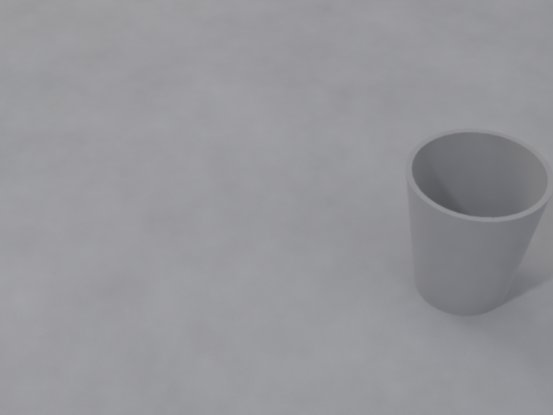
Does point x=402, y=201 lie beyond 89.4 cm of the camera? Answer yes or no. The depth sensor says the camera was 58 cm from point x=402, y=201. no
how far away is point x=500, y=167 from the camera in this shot 50.7 cm
